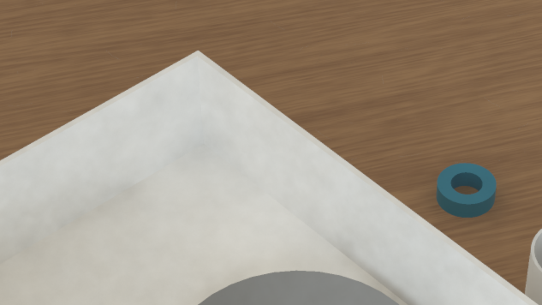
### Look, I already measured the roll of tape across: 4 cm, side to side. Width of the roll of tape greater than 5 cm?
no

